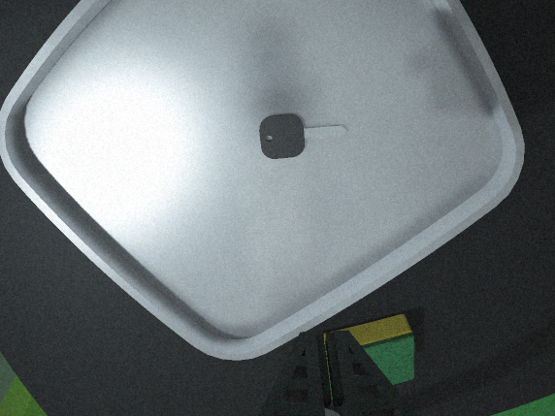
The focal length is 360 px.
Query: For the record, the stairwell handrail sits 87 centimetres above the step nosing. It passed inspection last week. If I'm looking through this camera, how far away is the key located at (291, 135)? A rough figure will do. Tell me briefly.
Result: Somewhere near 22 centimetres.
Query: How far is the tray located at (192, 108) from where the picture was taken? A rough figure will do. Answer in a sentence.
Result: I'd estimate 21 centimetres.
